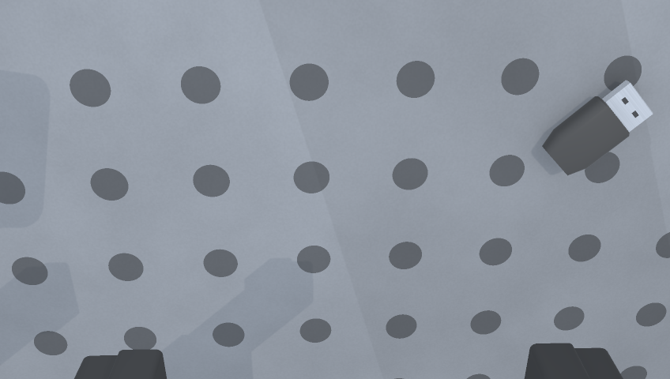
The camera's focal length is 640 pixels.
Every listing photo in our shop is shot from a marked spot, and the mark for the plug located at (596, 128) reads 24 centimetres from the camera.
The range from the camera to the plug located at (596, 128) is 24 centimetres.
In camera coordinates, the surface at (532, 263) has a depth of 28 centimetres.
